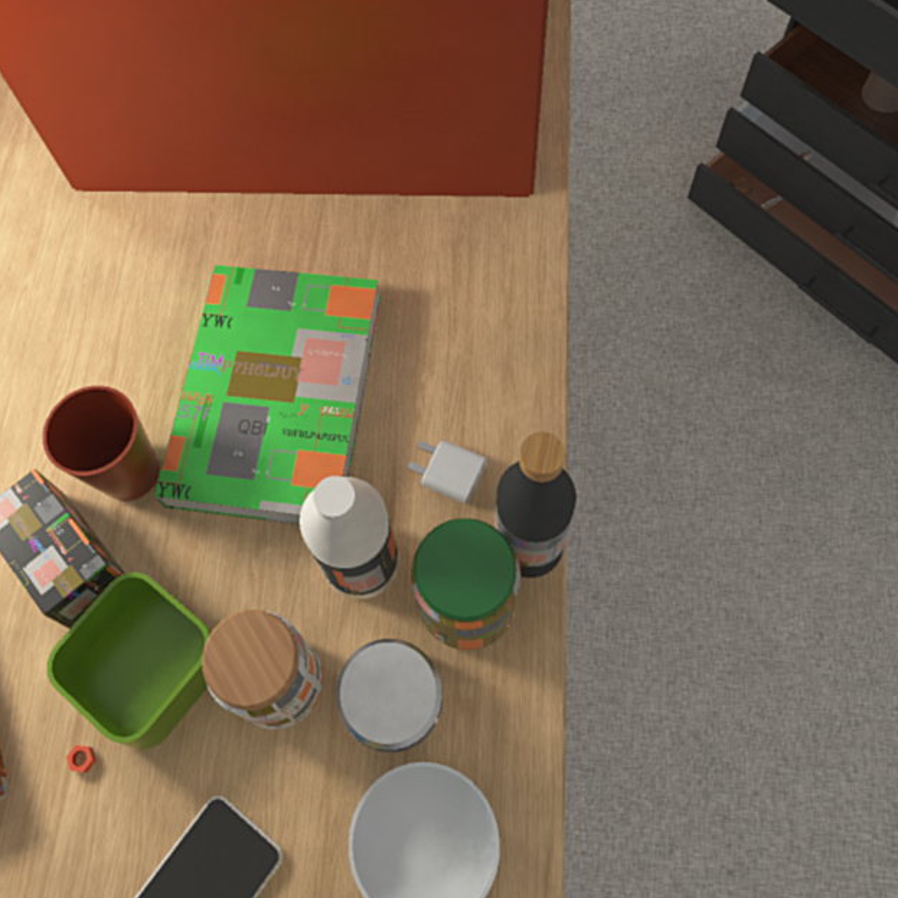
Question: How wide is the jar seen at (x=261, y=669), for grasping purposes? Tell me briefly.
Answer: 0.072 metres

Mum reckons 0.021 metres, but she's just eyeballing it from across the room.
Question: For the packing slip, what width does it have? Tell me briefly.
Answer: Probably around 0.072 metres.

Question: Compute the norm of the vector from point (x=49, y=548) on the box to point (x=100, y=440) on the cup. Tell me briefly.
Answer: Approximately 0.12 metres.

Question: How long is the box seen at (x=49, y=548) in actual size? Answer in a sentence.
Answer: I make the box seen at (x=49, y=548) about 0.122 metres.

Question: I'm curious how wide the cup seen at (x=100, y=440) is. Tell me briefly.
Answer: 0.109 metres

